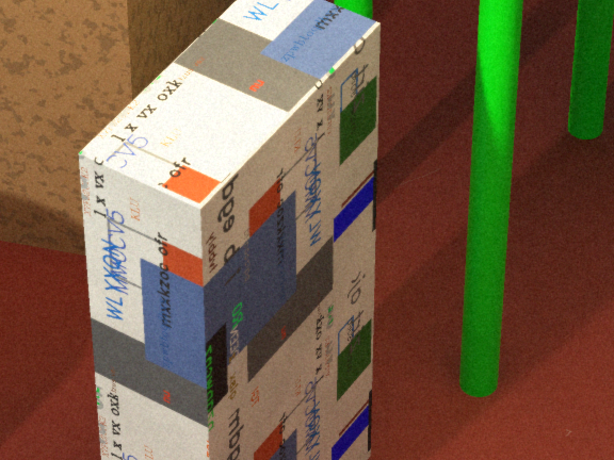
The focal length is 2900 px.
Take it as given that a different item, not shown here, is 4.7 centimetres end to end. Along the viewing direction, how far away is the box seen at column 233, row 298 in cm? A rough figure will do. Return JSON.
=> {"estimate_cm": 82}
